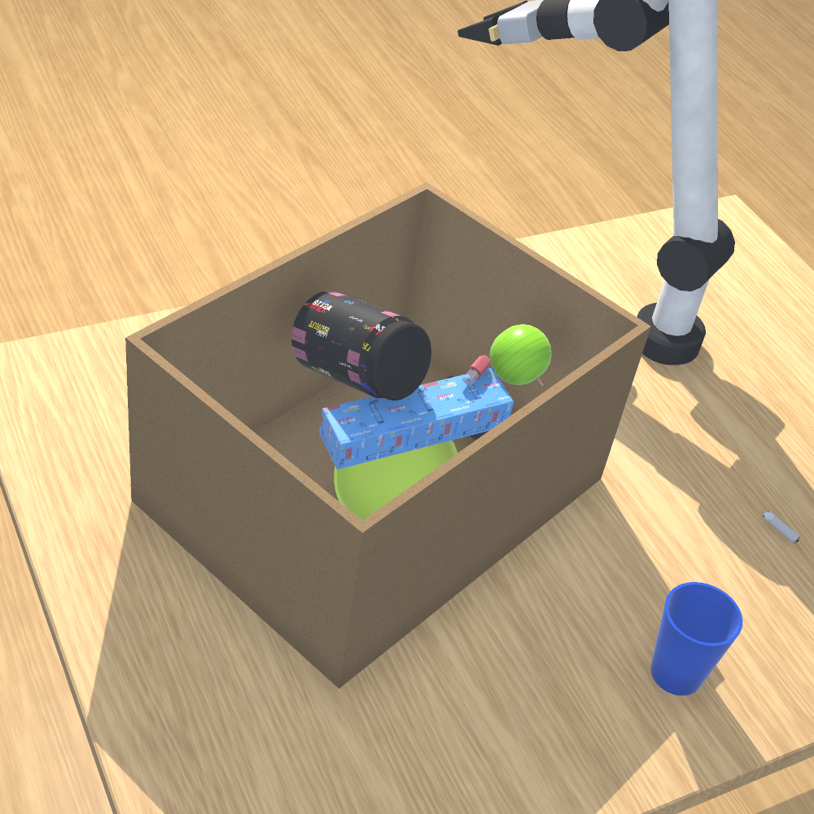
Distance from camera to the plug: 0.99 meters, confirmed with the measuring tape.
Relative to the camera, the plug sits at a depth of 0.99 meters.
